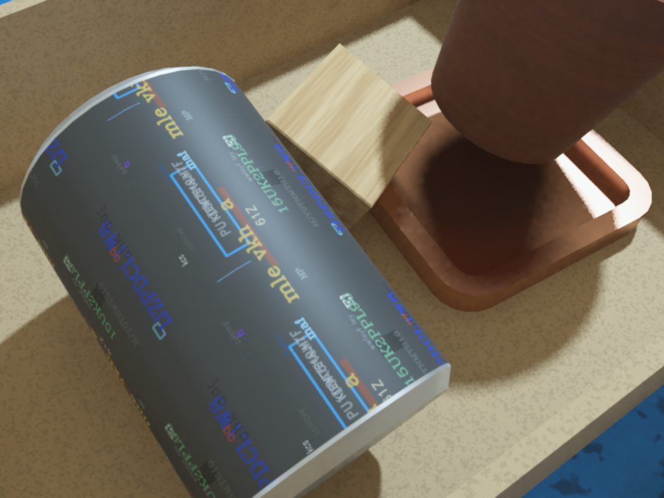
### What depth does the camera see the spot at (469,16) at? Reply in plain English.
It's 24.4 cm away.

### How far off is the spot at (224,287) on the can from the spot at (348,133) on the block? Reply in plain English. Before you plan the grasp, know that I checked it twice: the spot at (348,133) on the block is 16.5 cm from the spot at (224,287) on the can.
Straight line: 16.5 cm.

